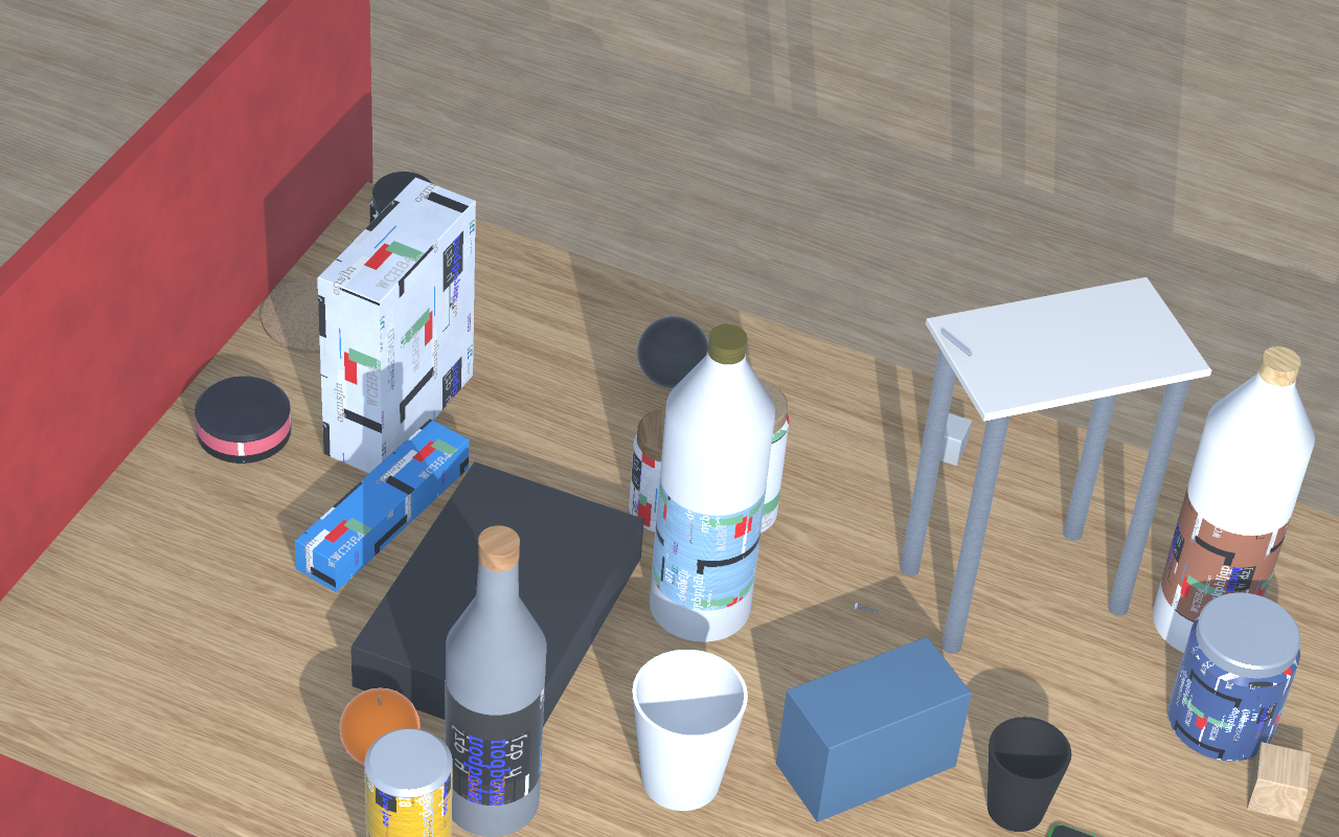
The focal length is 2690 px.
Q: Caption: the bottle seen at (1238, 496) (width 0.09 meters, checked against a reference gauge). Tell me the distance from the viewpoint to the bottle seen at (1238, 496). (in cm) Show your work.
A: Real span ≈ 9.0 cm (given)
Endpoints: (1187, 485), (1290, 517)
Span in the image = √((1290 - 1187)² + (517 - 485)²) = 108 px
Depth = focal length · real span / span in the image = 2690 · 9.0 / 108 = 224.2 cm
